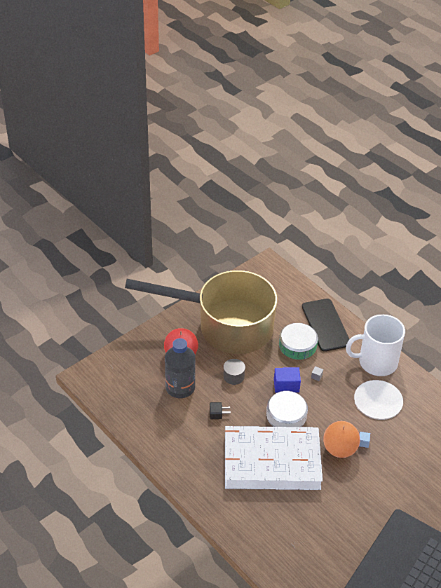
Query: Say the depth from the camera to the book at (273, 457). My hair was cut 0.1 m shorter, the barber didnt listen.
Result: 2.1 m
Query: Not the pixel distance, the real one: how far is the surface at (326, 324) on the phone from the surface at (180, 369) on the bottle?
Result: 0.4 m
